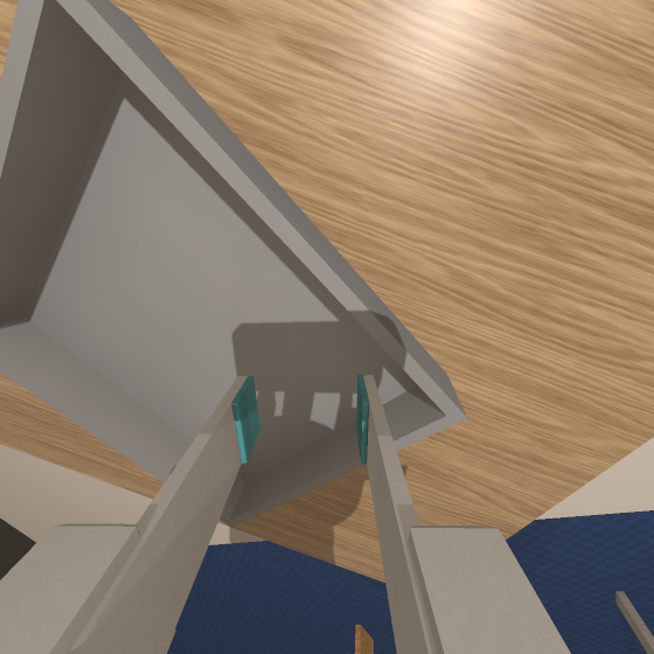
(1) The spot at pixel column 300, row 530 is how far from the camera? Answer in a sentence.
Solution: The camera is 22 centimeters from the spot at pixel column 300, row 530.
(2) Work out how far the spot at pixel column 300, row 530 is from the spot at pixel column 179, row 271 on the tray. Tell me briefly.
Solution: Approximately 23.2 centimeters.
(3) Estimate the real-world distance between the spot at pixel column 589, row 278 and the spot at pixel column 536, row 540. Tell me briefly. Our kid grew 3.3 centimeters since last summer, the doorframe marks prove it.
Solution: Looks like 181.3 centimeters.
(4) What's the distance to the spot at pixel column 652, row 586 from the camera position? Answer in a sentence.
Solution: The depth is 126.5 centimeters.
